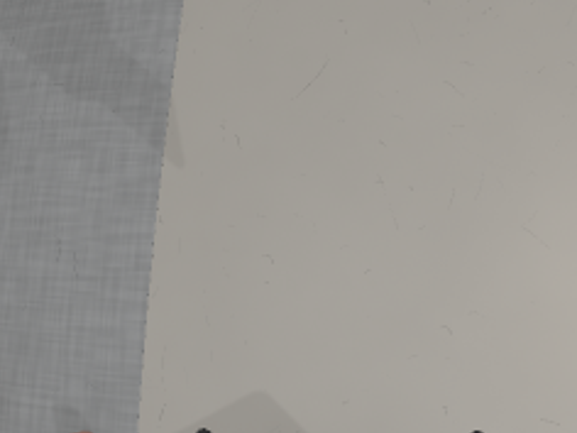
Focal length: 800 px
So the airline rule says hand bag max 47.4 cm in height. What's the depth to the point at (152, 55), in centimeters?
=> 28.6
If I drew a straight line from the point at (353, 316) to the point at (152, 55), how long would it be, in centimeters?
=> 12.2
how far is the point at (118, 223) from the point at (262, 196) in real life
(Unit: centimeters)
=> 5.3
